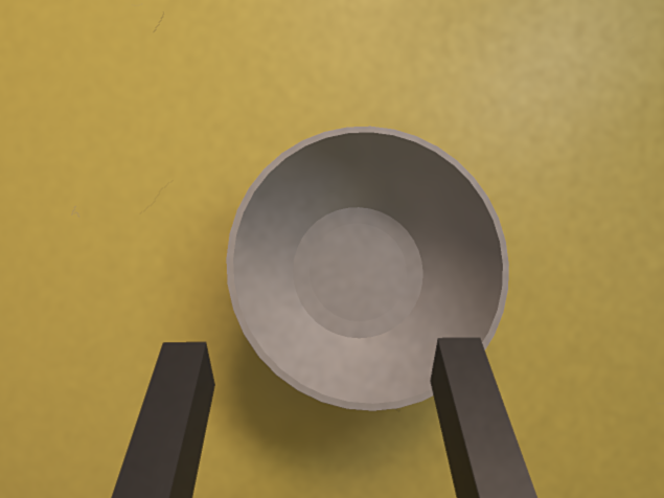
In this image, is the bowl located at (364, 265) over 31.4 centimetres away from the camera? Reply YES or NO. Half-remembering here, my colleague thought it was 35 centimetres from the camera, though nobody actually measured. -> NO.
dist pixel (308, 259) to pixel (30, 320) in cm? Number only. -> 14.3
